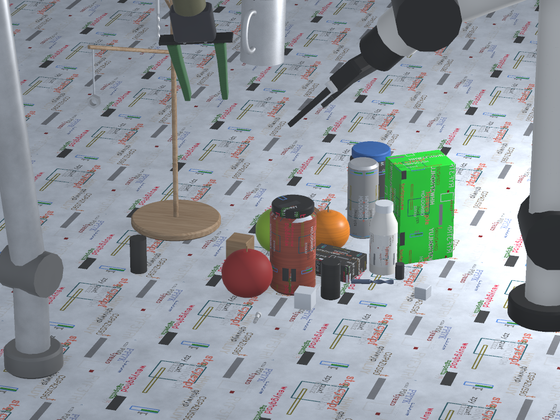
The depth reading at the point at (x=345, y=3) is 5.2 m.
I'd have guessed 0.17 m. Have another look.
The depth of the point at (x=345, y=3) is 5.2 m.
